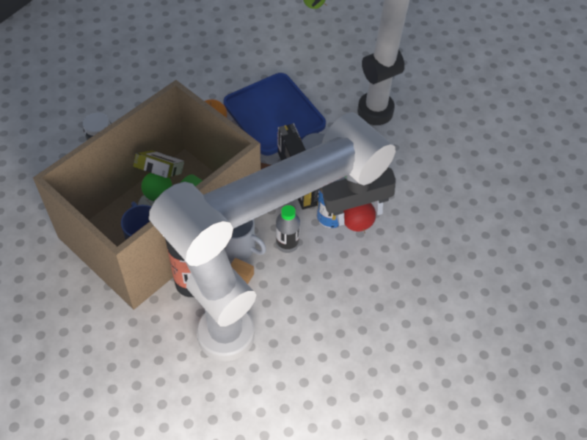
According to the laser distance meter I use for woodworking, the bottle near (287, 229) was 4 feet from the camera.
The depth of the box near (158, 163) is 4 feet.
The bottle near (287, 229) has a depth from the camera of 4 feet.
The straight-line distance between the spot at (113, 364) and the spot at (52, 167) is 1 foot.
